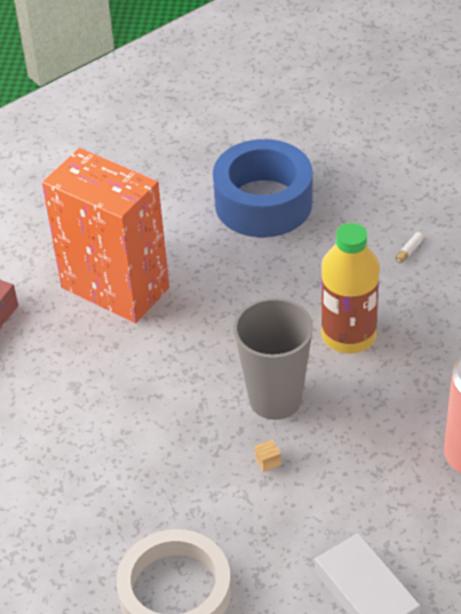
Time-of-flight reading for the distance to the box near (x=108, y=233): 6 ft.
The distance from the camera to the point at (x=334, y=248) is 6 ft.
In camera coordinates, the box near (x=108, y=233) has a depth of 6 ft.
